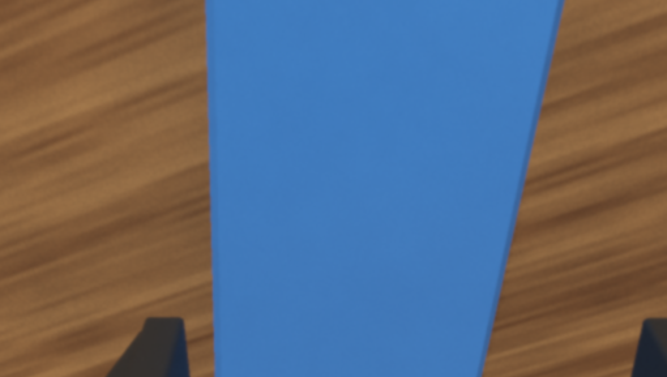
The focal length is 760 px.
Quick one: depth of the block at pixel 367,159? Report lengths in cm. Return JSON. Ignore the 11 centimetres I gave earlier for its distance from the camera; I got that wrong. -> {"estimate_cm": 12.4}
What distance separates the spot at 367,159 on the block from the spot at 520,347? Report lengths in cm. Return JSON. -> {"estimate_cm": 9}
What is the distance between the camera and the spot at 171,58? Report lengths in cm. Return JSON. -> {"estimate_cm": 14.9}
